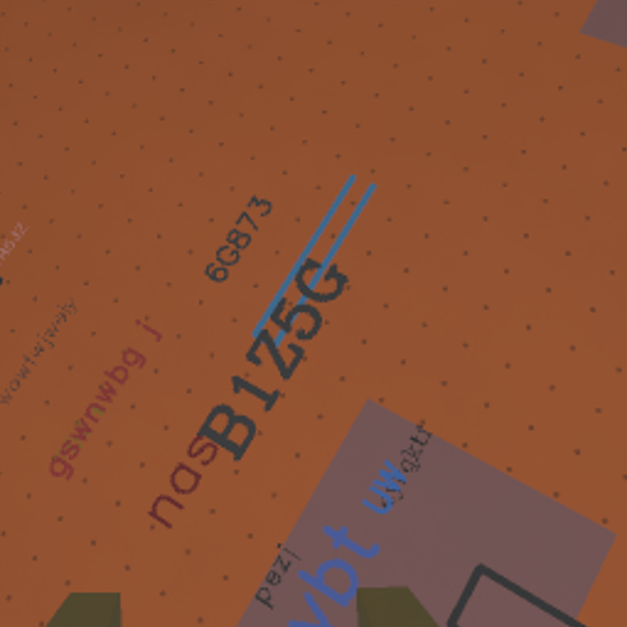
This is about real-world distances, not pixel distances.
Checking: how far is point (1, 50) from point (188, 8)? Approx. 8.6 cm.
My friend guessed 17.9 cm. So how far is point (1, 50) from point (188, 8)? Approx. 8.6 cm.
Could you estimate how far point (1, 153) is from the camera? Approx. 35.1 cm.
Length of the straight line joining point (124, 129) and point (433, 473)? Approx. 17.9 cm.
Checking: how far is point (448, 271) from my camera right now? Approx. 30.4 cm.
